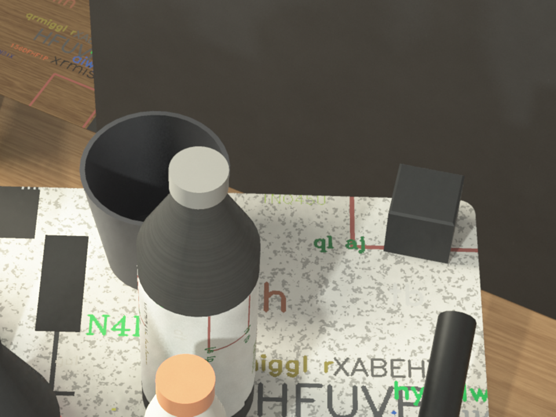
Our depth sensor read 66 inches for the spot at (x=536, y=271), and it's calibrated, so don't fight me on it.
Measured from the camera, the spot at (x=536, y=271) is 66 inches away.
